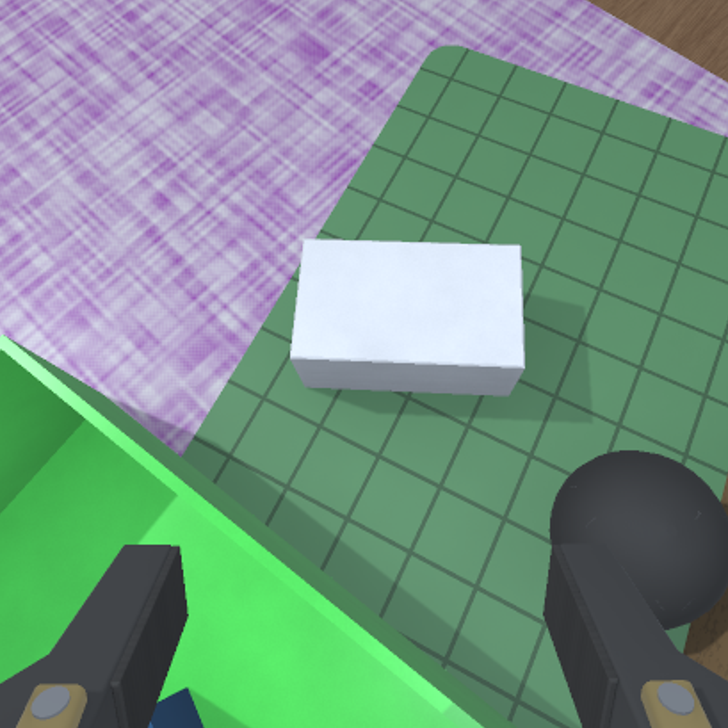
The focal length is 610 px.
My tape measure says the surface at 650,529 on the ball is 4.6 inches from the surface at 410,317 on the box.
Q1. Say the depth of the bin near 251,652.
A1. 10 inches

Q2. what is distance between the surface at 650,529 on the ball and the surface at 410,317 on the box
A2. 4.6 inches

